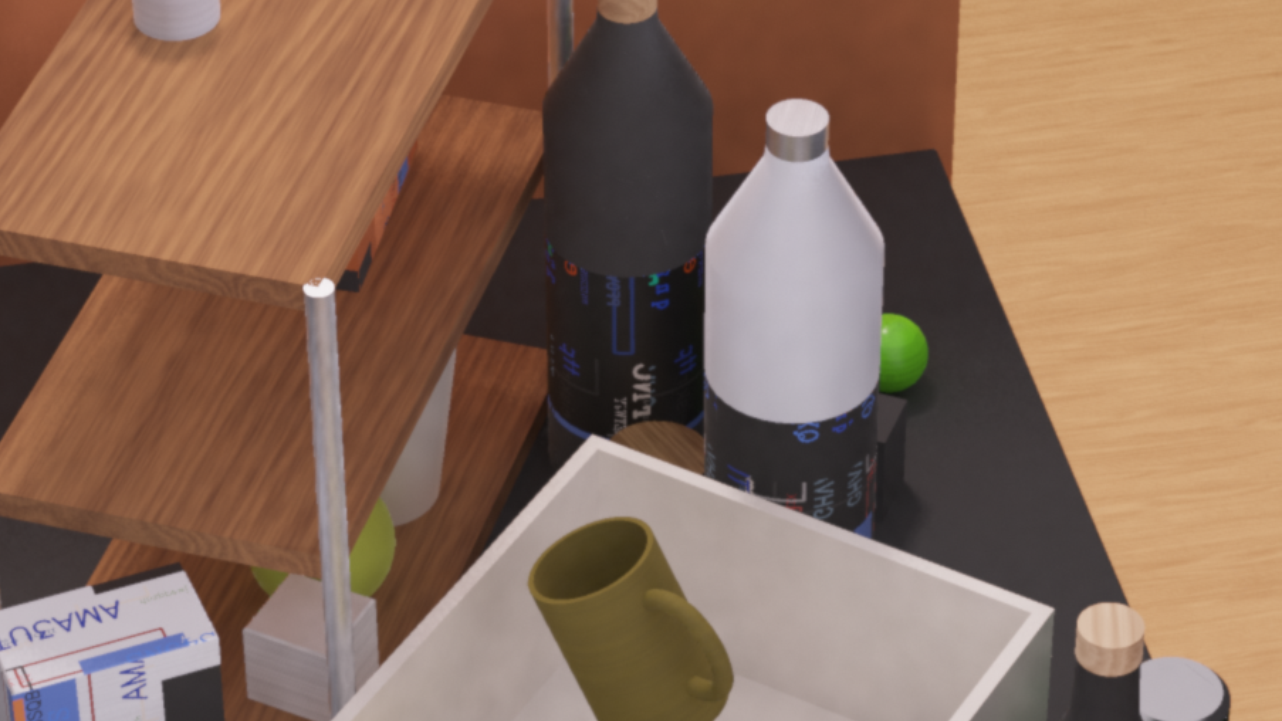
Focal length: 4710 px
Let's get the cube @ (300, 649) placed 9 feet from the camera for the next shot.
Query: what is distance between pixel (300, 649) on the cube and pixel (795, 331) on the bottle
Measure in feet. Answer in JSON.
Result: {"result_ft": 1}
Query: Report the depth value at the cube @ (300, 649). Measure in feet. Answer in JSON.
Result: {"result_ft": 8}
